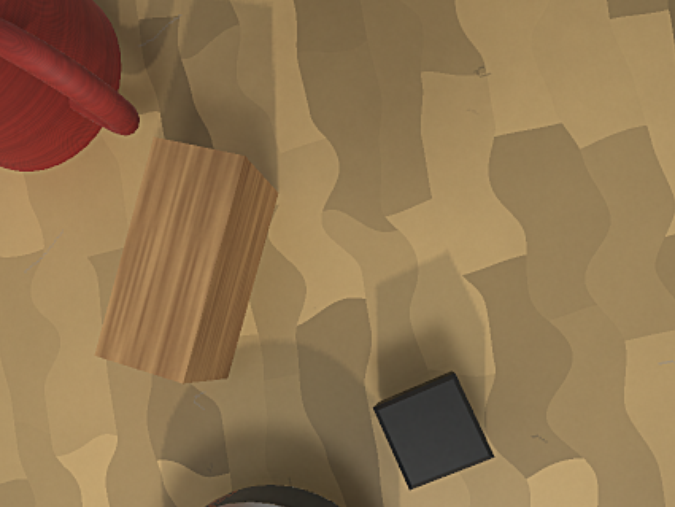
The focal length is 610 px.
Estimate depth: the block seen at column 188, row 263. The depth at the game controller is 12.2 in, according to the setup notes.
7.2 in
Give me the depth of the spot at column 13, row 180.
9.6 in
